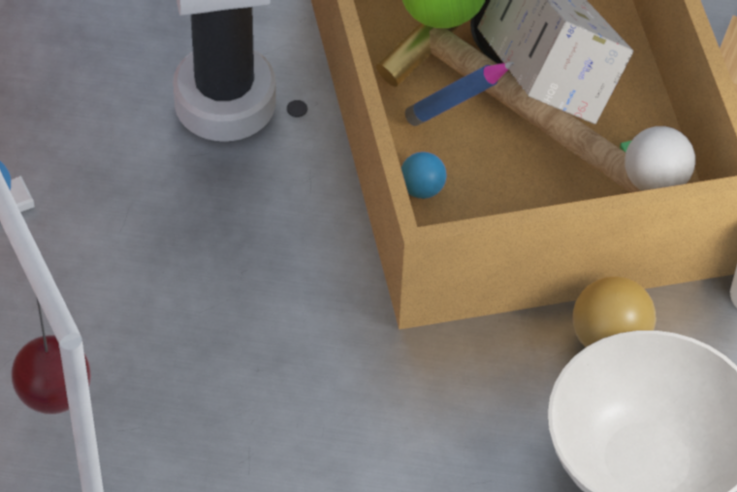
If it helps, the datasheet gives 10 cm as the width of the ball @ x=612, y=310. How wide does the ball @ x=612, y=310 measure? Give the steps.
Real span = 10.0 cm, as given
There's nothing to calculate: the width is 10.0 cm.
